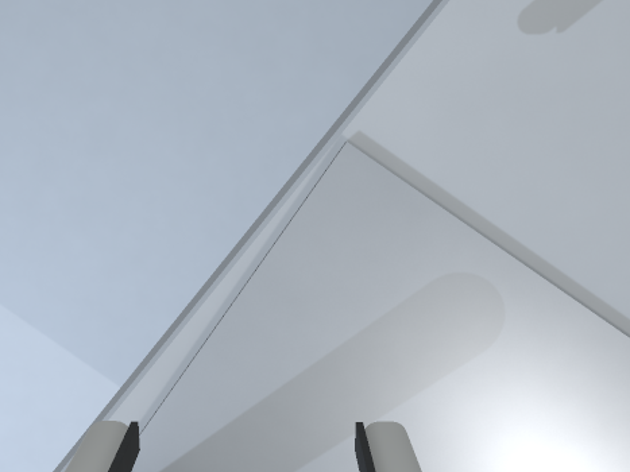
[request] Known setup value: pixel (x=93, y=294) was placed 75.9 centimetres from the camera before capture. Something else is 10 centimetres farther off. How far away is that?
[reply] 85.9 centimetres.
